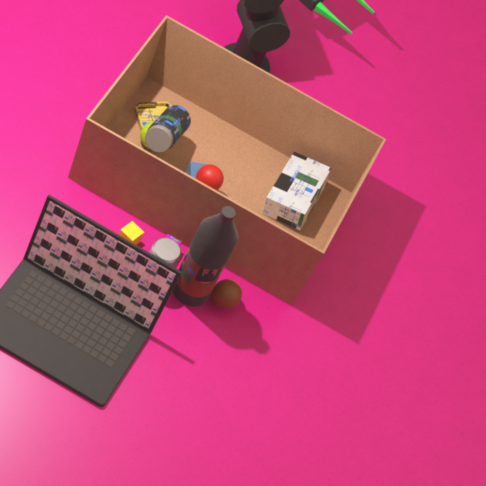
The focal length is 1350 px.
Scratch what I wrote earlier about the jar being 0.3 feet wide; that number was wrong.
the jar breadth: 0.2 feet
